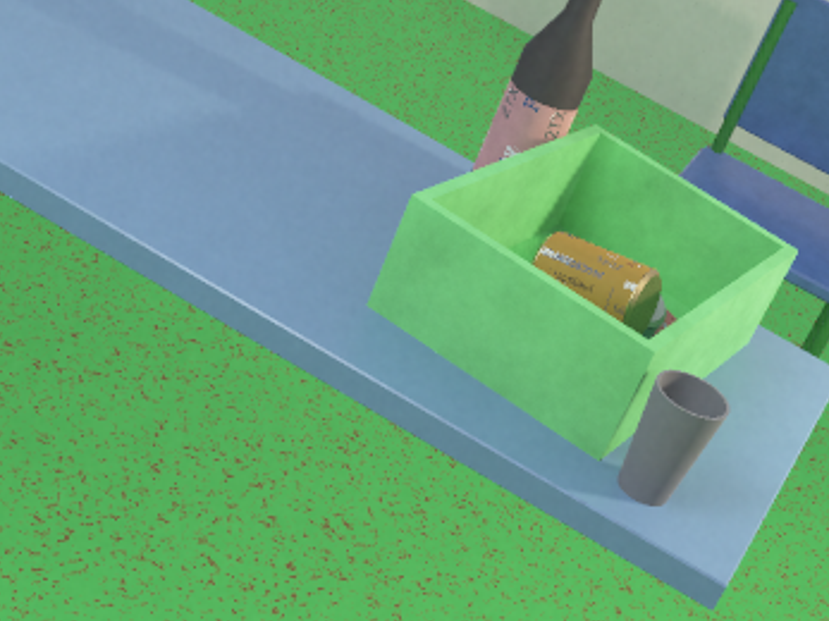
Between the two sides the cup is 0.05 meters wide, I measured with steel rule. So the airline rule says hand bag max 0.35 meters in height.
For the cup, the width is 0.05 meters.
